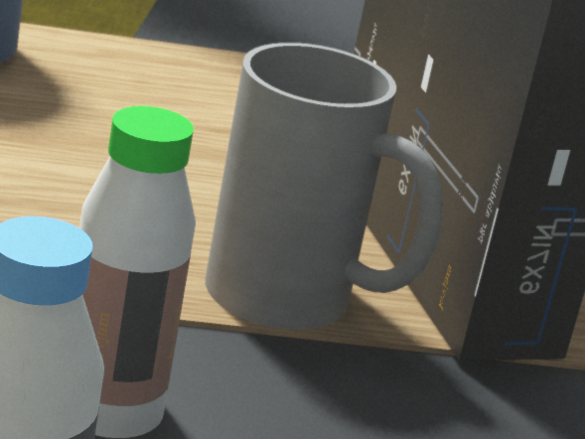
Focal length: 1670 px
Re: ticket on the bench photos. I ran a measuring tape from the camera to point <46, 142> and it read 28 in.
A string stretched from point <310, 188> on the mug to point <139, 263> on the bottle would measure 3.8 in.
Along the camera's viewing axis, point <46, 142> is 28 in out.
